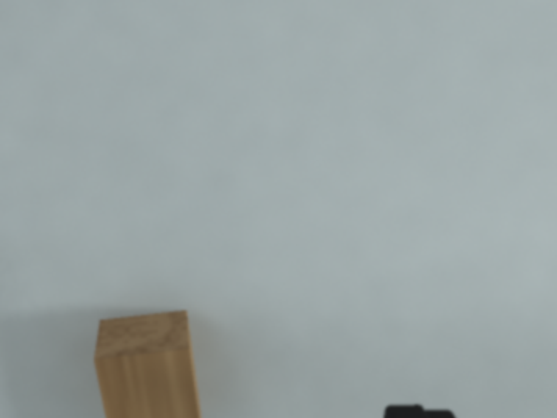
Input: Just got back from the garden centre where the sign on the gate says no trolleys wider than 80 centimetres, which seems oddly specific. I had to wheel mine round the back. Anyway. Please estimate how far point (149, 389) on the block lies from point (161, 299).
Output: That's roughly 2.7 centimetres.
